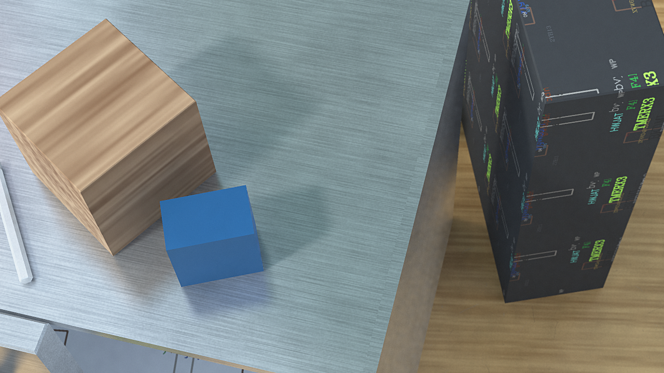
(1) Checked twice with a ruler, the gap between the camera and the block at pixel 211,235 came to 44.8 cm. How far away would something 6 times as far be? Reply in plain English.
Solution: Going by the figure you gave, it's 268.8 cm.
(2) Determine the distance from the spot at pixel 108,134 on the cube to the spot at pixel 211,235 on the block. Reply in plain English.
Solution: The spot at pixel 108,134 on the cube and the spot at pixel 211,235 on the block are 5.6 cm apart.
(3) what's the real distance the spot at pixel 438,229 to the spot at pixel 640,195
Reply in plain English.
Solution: Going straight from the spot at pixel 438,229 to the spot at pixel 640,195 covers 18.3 cm.
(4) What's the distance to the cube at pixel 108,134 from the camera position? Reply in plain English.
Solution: The cube at pixel 108,134 sits 44.6 cm from the camera.
